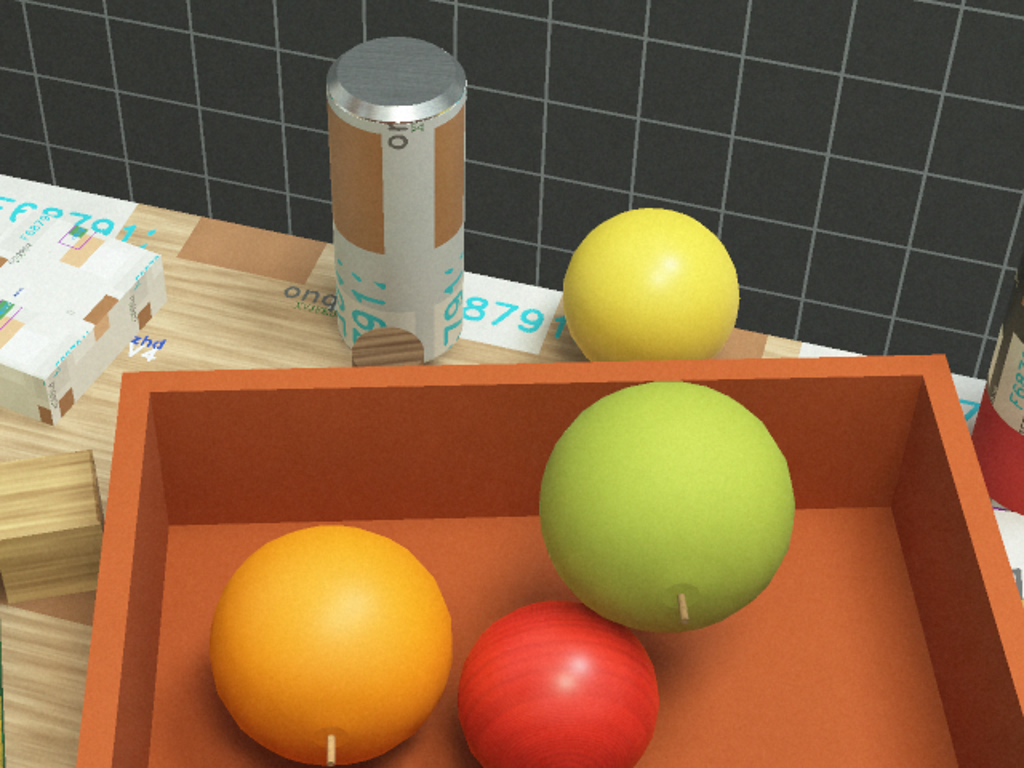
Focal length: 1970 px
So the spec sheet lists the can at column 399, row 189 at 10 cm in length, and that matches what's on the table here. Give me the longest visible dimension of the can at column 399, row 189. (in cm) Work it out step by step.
Real size = 10.0 cm (as stated)
No estimate is needed, so the answer is 10.0 cm.
